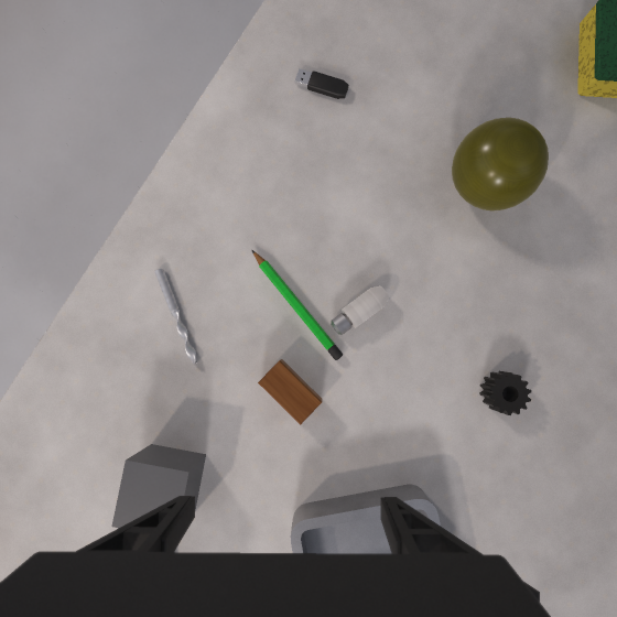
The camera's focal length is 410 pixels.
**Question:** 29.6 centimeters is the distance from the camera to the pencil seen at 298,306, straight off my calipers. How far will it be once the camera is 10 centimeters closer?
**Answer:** 19.6 centimeters

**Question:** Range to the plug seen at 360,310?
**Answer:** about 28.5 centimeters

